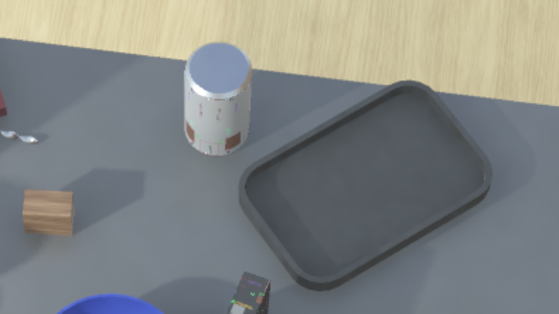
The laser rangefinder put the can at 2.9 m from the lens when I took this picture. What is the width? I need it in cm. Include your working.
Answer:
Distance ~ 290.0 cm (as stated)
Endpoints: (186, 97), (250, 99)
Size in pixels = sqrt((250 - 186)**2 + (99 - 97)**2) = 64 px
Focal length ~ 2320 px
Actual size = distance * size in pixels / focal length = 290.0 * 64 / 2320 = 8.0 cm
